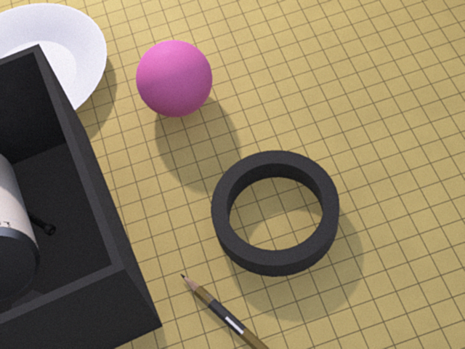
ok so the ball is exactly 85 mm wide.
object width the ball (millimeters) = 85
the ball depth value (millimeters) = 713
